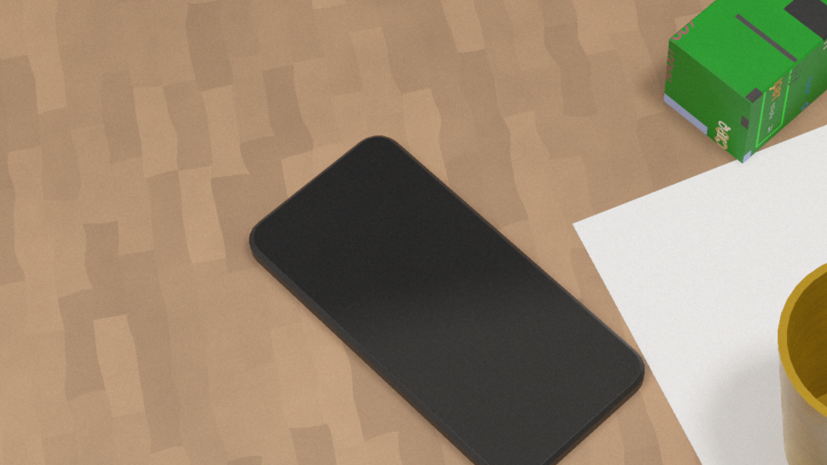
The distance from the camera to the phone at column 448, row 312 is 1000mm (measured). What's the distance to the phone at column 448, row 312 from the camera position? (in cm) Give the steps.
Distance from the camera = 100.0 cm (as stated)
So the depth is 100.0 cm.
